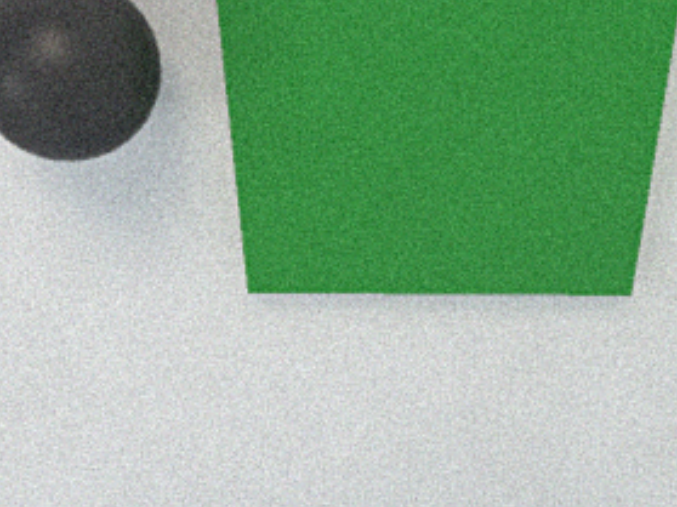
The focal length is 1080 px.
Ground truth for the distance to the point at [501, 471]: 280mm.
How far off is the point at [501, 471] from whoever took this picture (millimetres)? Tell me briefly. 280mm, going by the figure you gave.
